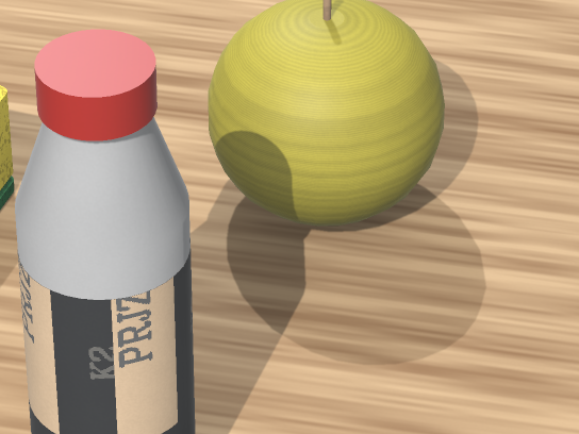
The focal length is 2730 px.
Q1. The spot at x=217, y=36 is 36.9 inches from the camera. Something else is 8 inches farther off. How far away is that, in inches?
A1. That would be 44.9 inches.

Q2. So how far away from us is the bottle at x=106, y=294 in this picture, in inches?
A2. Depth: 27.1 inches.

